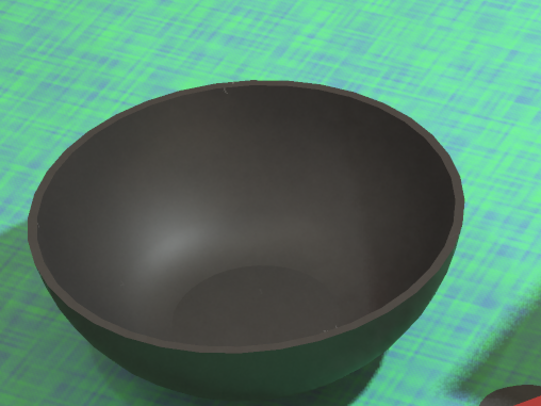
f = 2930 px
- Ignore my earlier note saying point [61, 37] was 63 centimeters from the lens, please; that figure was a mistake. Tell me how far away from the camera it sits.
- 110 centimeters.
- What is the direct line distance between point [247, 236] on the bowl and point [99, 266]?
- 6 centimeters.
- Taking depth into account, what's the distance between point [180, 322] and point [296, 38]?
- 17 centimeters.
